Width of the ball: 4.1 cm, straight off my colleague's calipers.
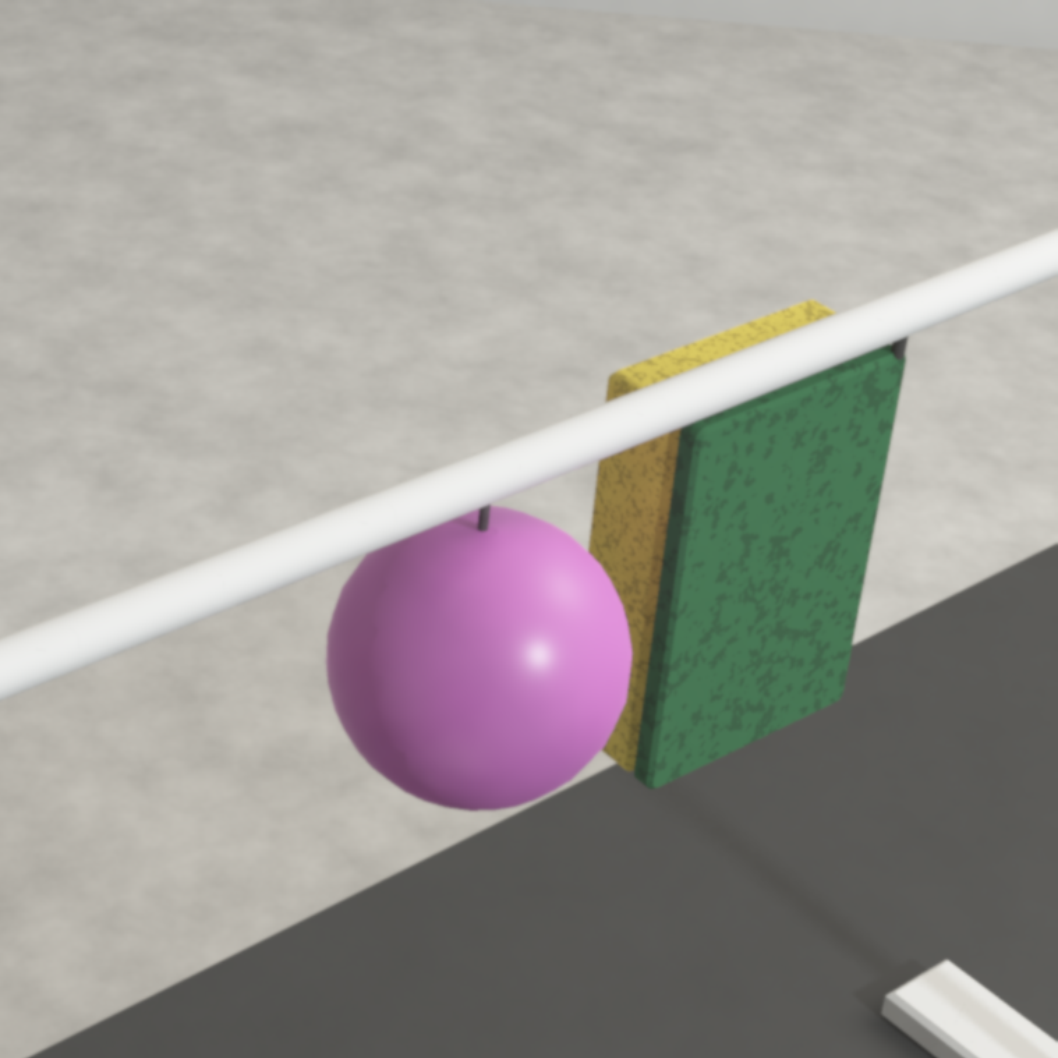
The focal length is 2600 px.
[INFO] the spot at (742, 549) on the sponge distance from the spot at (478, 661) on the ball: 6.8 cm
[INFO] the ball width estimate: 4.1 cm
